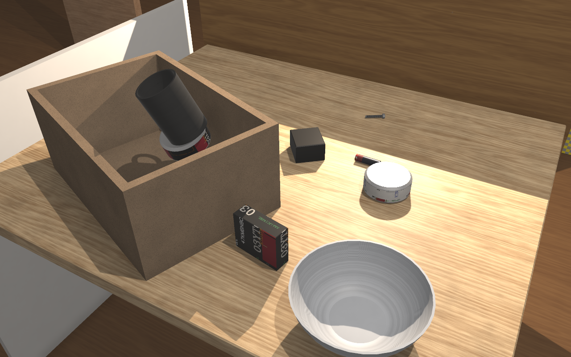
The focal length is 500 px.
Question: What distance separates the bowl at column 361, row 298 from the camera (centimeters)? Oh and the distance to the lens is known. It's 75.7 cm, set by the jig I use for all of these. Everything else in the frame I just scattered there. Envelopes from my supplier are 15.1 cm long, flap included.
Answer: 75.7

